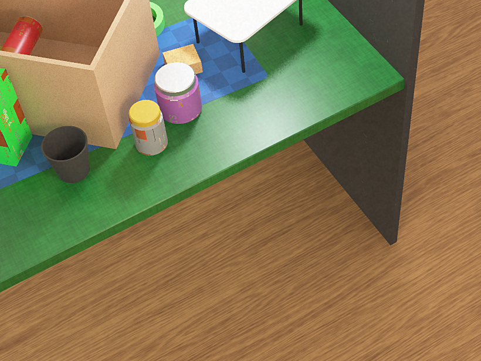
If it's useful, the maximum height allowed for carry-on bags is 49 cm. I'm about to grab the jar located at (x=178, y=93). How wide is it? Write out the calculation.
Distance ≈ 172.0 cm
Edge pixels: (156, 96), (199, 89)
Size in the image = √((199 − 156)² + (96 − 89)²) = 44 px
Focal length ≈ 900 px
Real size = distance × size in the image / focal length = 172.0 × 44 / 900 = 8.4 cm
